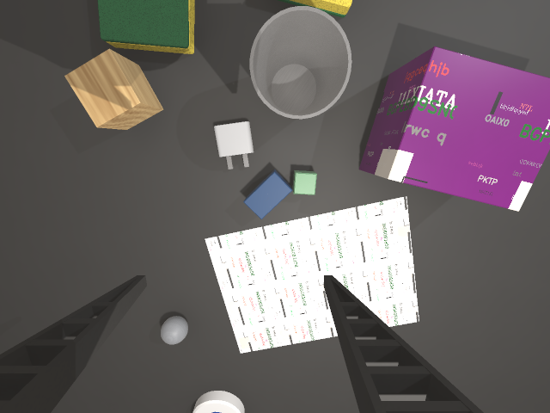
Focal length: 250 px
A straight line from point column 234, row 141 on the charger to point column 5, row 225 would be 36.8cm long.
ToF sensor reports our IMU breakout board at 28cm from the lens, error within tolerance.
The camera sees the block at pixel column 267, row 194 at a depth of 32.2cm.
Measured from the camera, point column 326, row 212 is 36.1cm away.
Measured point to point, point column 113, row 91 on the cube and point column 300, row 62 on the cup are 21.3cm apart.
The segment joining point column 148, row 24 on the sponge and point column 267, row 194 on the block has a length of 23.5cm.
